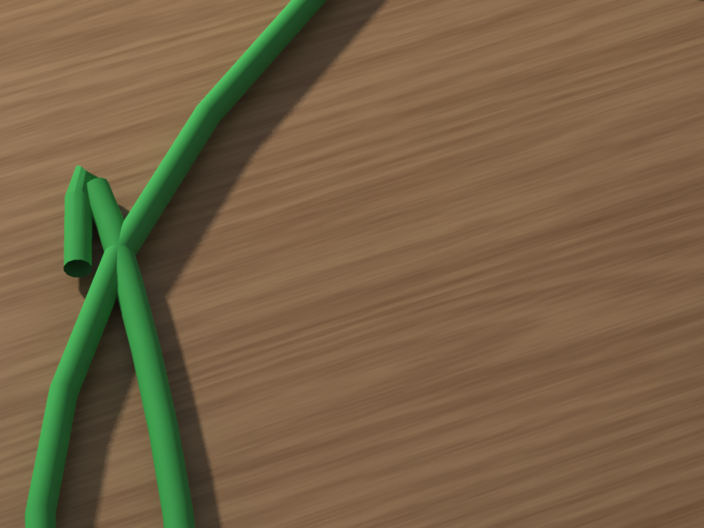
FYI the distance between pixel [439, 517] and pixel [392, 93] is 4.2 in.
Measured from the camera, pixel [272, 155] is 20.1 in away.
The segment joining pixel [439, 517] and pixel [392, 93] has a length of 4.2 in.
